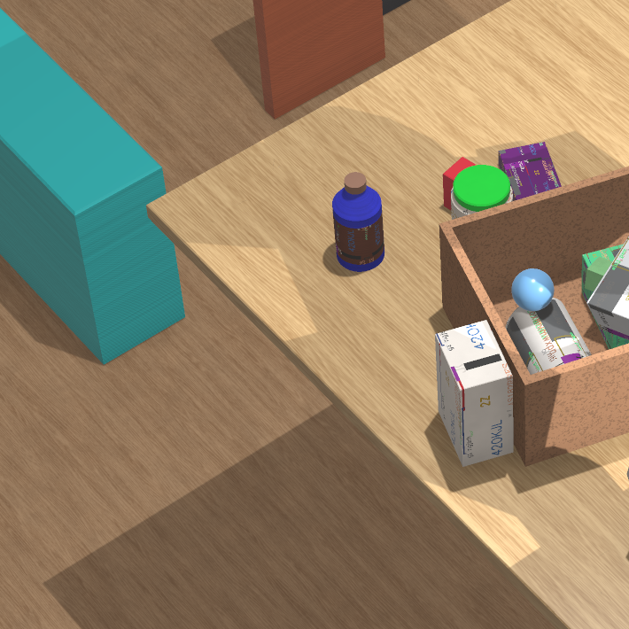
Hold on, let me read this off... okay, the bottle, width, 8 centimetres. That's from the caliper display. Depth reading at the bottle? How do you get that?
Real size ≈ 8.0 cm (your figure)
Edge pixels: (334, 223), (382, 220)
Apparent size = √((382 − 334)² + (223 − 220)²) = 48 px
Focal length ≈ 2690 px
Distance from the camera = focal length × real size / apparent size = 2690 × 8.0 / 48 = 448.3 cm
